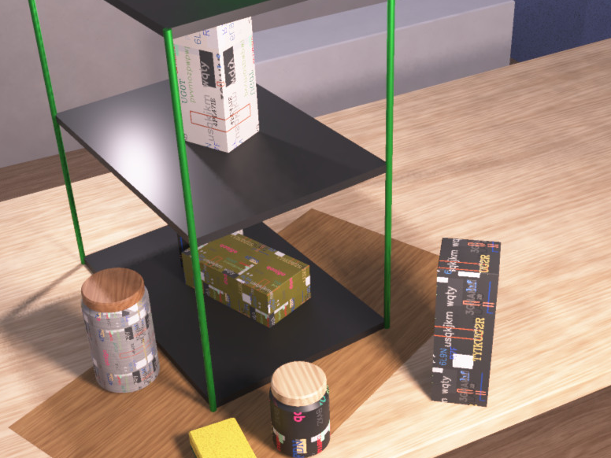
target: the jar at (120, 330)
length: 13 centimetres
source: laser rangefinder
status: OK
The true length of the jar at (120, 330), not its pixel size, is 13 centimetres.
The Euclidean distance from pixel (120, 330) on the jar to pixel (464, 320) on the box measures 33.4 centimetres.
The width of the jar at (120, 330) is 6.5 centimetres.
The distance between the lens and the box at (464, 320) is 90.2 centimetres.
